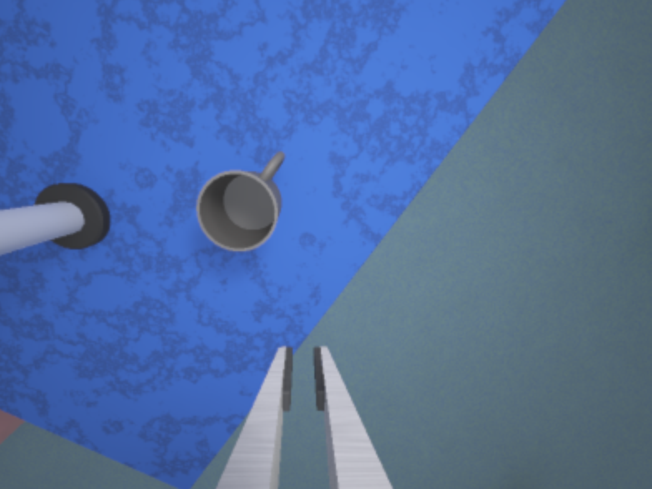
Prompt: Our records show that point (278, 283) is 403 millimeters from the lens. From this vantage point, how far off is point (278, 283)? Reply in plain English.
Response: Measured from the camera, point (278, 283) is 403 millimeters away.

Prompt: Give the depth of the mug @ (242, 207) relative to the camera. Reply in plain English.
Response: Measured from the camera, the mug @ (242, 207) is 371 millimeters away.

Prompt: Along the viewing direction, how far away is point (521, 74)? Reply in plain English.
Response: Point (521, 74) sits 990 millimeters from the camera.

